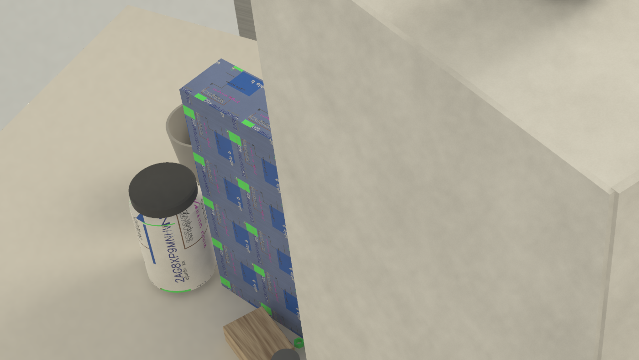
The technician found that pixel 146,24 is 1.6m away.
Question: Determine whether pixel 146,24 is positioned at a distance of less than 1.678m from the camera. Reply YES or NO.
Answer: YES

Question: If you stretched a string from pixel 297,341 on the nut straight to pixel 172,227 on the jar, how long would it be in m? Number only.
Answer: 0.162

